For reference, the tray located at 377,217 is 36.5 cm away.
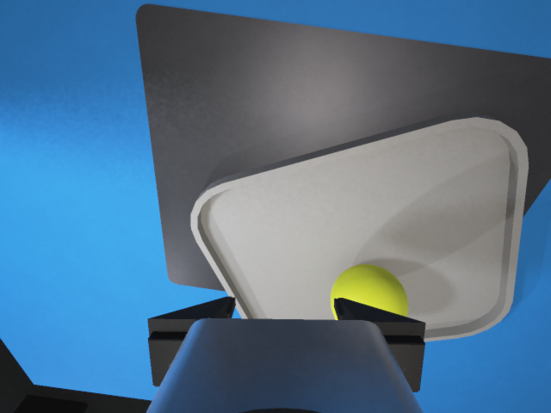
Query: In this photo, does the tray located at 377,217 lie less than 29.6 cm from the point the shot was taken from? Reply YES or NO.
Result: NO
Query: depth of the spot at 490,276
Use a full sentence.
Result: The depth of the spot at 490,276 is 40.1 cm.
